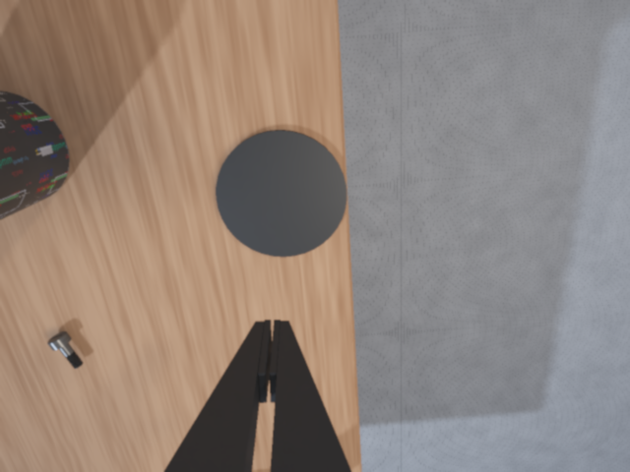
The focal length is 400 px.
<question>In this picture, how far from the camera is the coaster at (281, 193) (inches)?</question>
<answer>11.2 inches.</answer>
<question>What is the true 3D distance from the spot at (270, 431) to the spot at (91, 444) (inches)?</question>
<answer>6.6 inches.</answer>
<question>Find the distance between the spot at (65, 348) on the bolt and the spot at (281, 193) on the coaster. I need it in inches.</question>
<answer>8.5 inches.</answer>
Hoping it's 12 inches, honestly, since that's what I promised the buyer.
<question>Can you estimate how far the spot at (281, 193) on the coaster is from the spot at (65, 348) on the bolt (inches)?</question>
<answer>8.5 inches.</answer>
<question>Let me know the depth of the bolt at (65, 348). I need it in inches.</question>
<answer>12.6 inches.</answer>
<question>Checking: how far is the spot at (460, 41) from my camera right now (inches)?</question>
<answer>32.5 inches.</answer>
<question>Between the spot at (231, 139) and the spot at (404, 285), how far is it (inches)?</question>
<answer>32.9 inches.</answer>
